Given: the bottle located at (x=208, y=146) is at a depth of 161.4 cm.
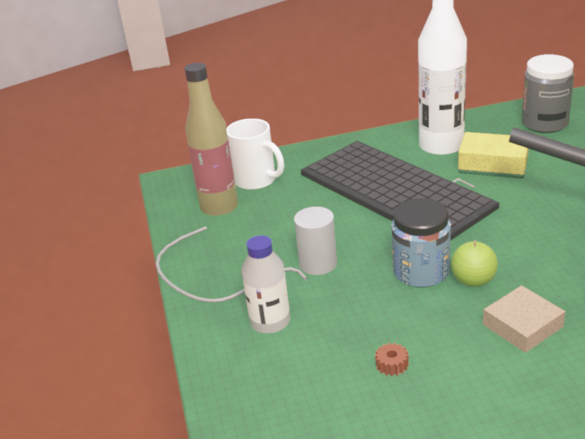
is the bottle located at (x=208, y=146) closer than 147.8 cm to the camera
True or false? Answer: false
